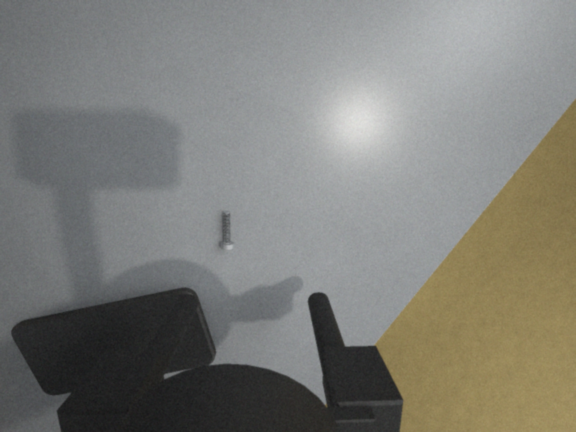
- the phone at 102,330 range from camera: 8.8 inches.
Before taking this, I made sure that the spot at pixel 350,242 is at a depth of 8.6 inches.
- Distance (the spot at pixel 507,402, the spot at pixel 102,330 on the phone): 80.6 inches.
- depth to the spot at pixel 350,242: 8.6 inches.
